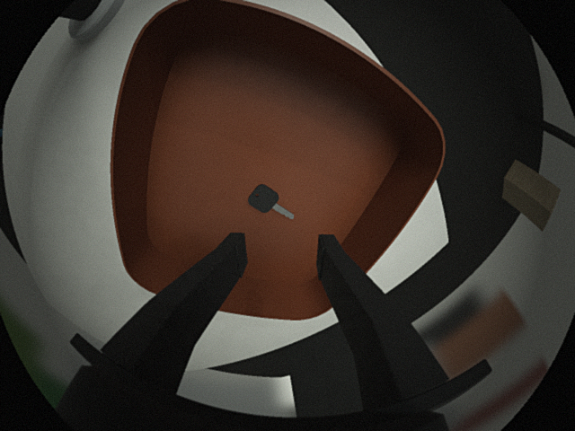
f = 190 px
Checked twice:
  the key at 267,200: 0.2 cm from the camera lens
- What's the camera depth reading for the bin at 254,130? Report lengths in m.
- Roughly 0.161 m.
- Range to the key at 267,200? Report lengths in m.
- It looks closer to 0.2 m, so I'd double-check that 0.2 cm.
